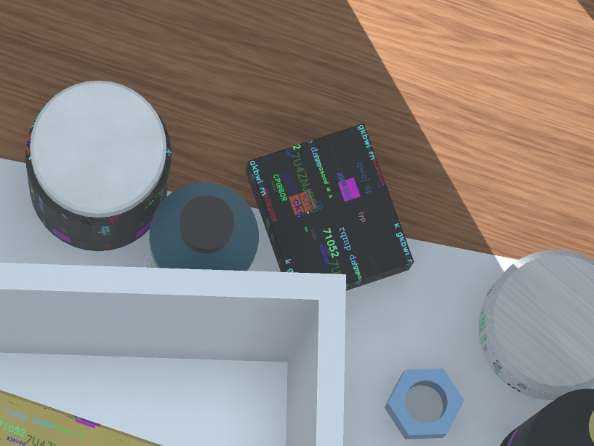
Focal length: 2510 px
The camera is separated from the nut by 1.5 m.
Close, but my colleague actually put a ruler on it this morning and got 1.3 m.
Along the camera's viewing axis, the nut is 1.3 m out.
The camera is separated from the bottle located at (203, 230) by 1.2 m.
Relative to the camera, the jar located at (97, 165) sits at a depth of 1.2 m.
